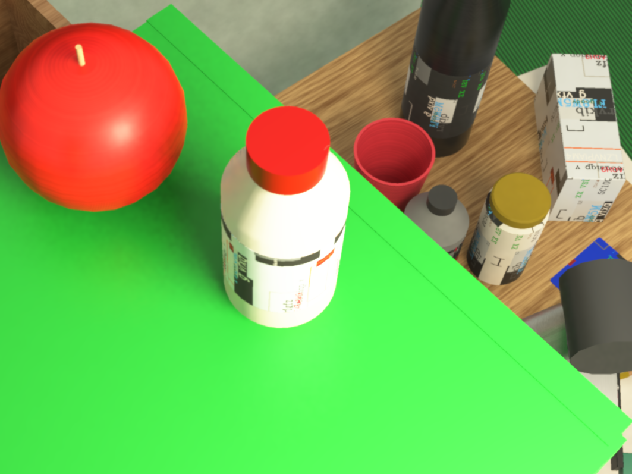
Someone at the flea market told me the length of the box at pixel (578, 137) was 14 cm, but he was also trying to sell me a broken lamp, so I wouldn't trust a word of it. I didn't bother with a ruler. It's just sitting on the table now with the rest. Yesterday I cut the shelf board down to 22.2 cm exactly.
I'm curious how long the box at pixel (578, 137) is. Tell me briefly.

19.4 cm end to end.

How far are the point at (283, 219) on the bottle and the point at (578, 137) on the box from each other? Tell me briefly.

Just about 89.8 cm.

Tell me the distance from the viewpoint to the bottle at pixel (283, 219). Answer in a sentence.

The bottle at pixel (283, 219) sits about 40.7 cm away.

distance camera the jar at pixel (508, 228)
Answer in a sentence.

Its depth is about 114 cm.

